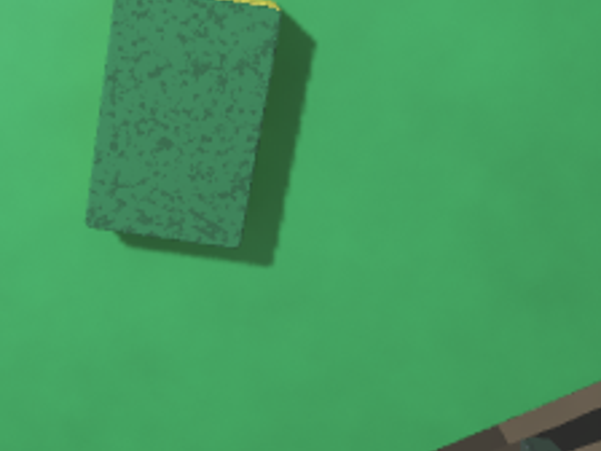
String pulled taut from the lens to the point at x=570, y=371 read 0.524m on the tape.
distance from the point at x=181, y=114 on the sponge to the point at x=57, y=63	0.06m.
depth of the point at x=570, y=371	0.524m.
